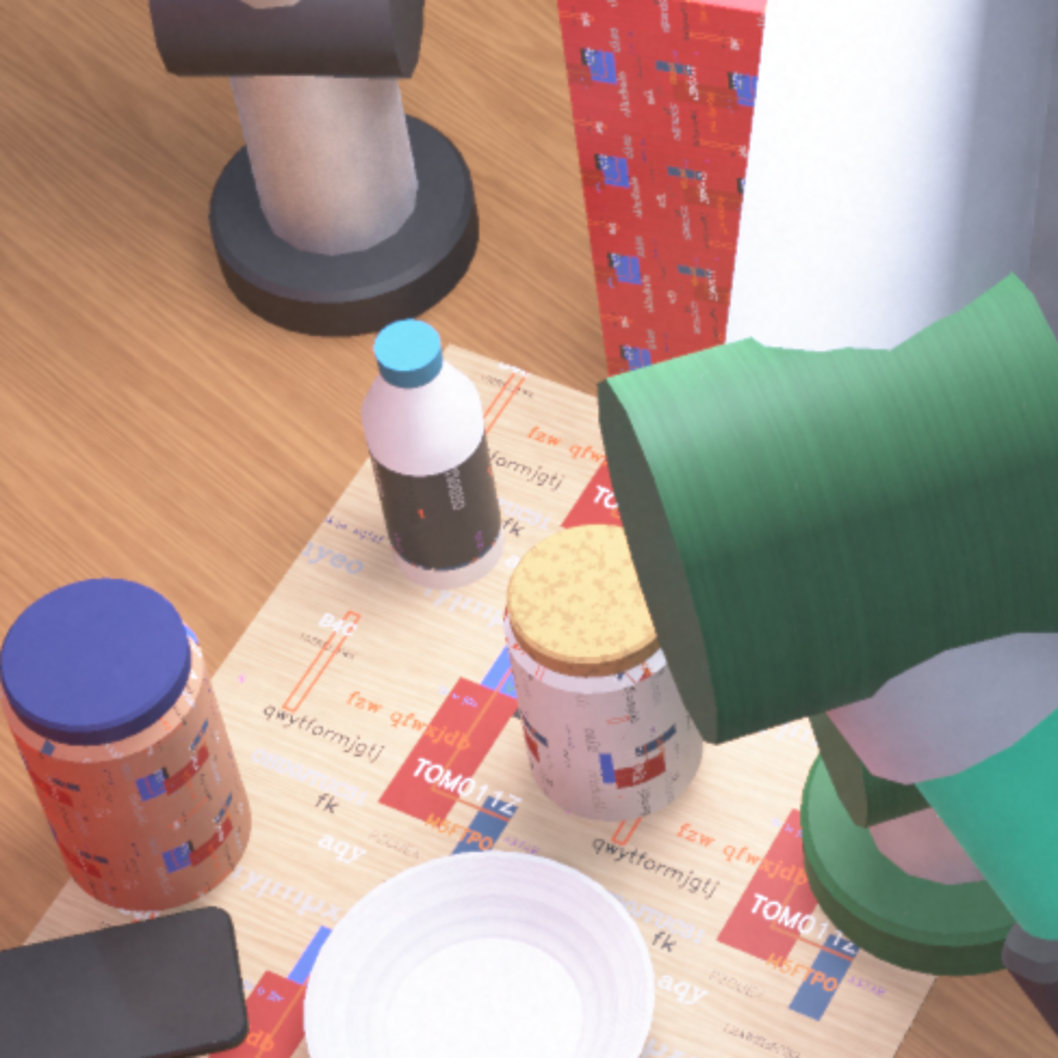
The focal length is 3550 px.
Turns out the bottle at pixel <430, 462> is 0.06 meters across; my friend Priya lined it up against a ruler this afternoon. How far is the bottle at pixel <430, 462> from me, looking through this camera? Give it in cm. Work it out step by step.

Actual size = 6.0 cm (your figure)
Edge pixels: (374, 466), (486, 442)
Size in the image = √((486 - 374)² + (466 - 442)²) = 115 px
Depth = focal length · actual size / size in the image = 3550 · 6.0 / 115 = 185.2 cm
